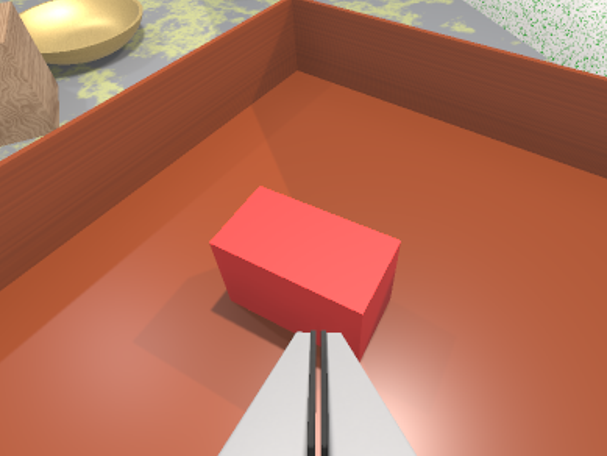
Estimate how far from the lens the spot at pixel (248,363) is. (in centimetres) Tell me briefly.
Somewhere near 17.3 centimeters.
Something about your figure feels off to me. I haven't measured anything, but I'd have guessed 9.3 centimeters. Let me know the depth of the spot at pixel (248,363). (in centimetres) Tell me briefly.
Maybe 17.3 centimeters.
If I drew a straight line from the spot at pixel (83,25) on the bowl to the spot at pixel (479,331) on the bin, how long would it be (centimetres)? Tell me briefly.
That's roughly 40.3 centimeters.
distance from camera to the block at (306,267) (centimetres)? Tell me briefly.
About 14.9 centimeters.
